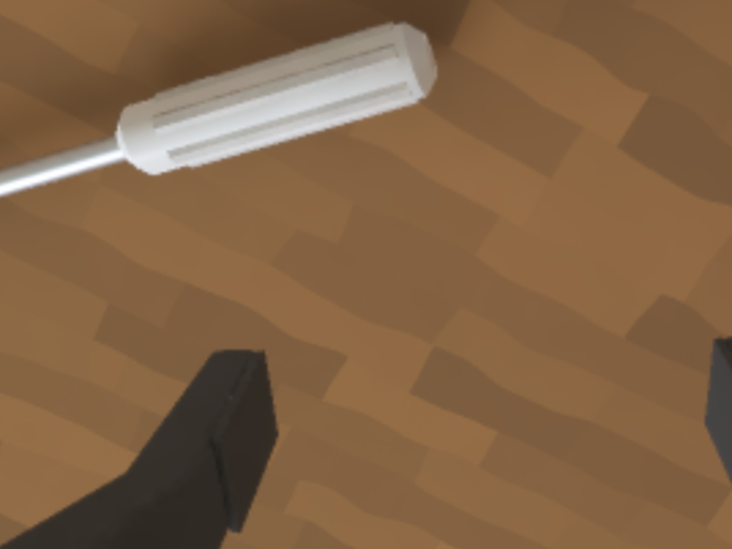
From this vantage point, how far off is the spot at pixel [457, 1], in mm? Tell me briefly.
Estimated at 141 mm.
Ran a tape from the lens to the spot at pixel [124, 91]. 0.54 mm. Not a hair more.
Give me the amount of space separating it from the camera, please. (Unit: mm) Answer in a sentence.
About 162 mm, going by the photo. Is 0.54 mm a typo?
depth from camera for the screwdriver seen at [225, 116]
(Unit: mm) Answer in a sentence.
The depth is 144 mm.
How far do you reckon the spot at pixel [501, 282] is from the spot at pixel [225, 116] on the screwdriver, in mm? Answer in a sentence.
It comes to 68 mm.
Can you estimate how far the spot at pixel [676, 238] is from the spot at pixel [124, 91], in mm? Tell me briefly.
About 121 mm.
